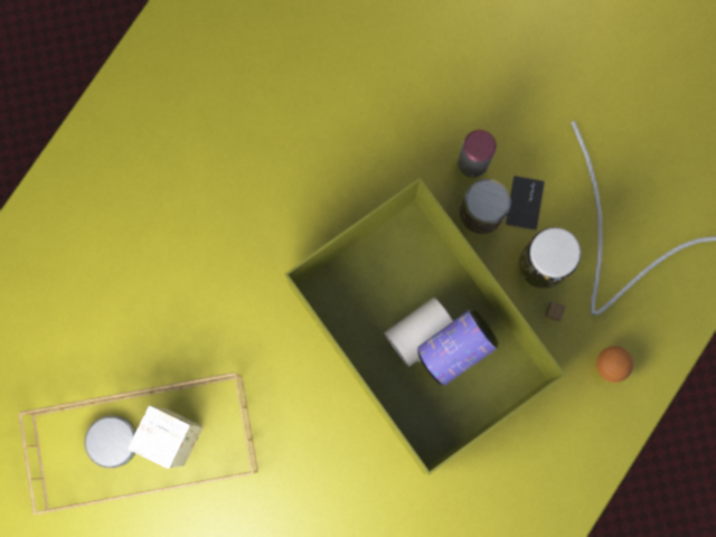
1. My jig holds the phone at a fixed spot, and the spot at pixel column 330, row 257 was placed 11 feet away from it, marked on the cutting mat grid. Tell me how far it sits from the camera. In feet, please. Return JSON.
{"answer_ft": 11}
